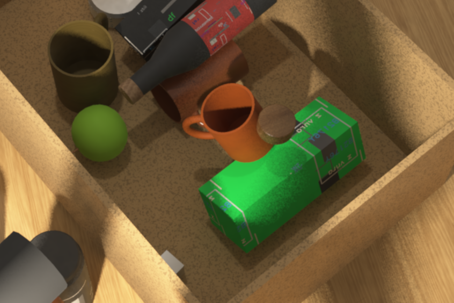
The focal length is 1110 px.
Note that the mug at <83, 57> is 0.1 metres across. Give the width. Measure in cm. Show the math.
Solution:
Actual size ≈ 10.0 cm (as stated)
So the width is 10.0 cm.
